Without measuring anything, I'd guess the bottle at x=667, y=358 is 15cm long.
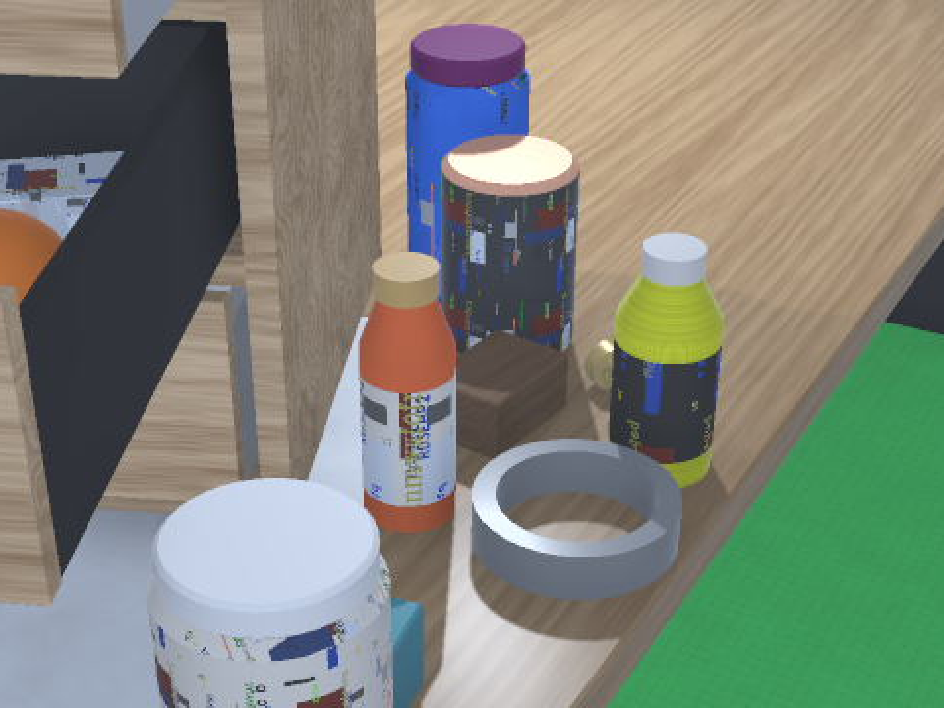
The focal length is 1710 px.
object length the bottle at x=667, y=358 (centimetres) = 11
